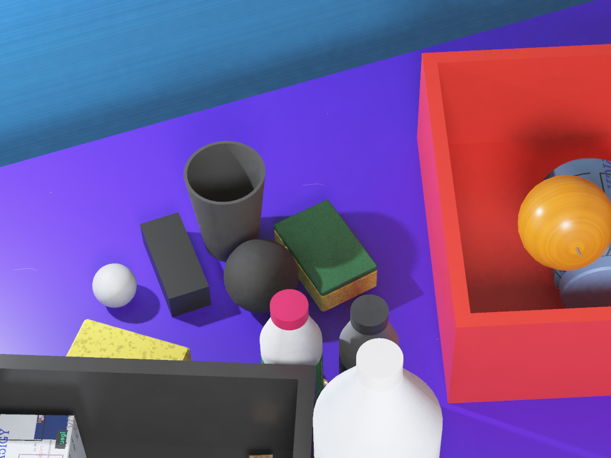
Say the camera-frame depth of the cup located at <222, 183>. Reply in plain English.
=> The cup located at <222, 183> has a depth from the camera of 136.5 centimeters.
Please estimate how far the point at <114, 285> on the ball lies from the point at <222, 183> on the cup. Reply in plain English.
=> Going straight from the point at <114, 285> on the ball to the point at <222, 183> on the cup covers 13.9 centimeters.
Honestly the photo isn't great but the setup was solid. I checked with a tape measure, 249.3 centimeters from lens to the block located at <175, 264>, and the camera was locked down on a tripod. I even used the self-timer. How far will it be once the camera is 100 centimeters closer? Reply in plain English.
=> It works out to 149.3 centimeters.
